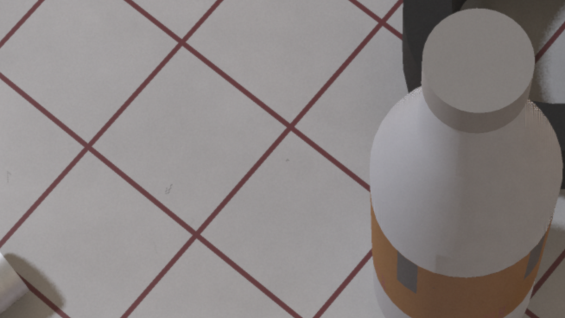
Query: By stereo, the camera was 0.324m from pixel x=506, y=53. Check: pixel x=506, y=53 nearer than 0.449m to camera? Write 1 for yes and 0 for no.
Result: 1
